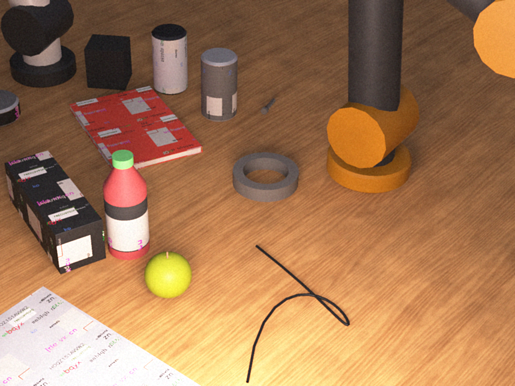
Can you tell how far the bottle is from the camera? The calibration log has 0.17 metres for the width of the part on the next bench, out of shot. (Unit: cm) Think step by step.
Actual size ~ 6.0 cm
Edge pixels: (104, 206), (146, 203)
Size in the image = sqrt((146 - 104)**2 + (206 - 203)**2) = 42 px
Focal length ~ 910 px
Depth = focal length * actual size / size in the image = 910 * 6.0 / 42 = 130.0 cm
